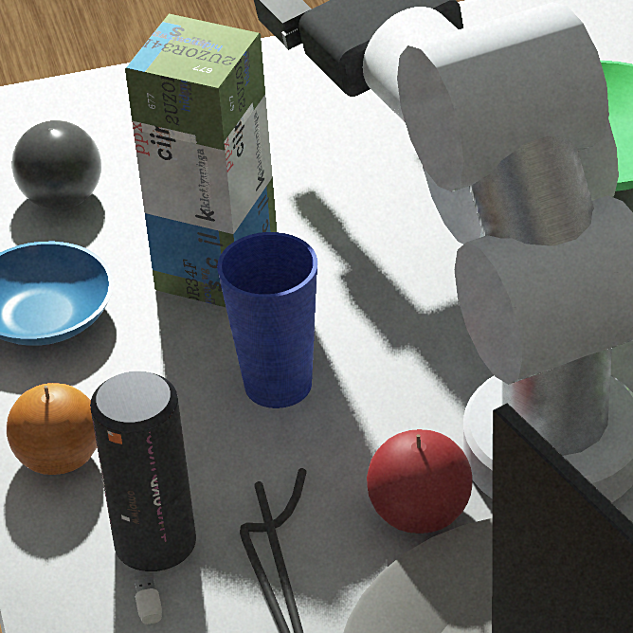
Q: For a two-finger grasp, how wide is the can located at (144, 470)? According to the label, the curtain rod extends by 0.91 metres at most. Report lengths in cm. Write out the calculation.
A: Distance from the camera ≈ 140.7 cm
Edges: (102, 478), (186, 464)
Apparent size = √((186 - 102)² + (478 - 464)²) = 85 px
Focal length ≈ 2270 px
Physical size = distance from the camera · apparent size / focal length = 140.7 · 85 / 2270 = 5.3 cm
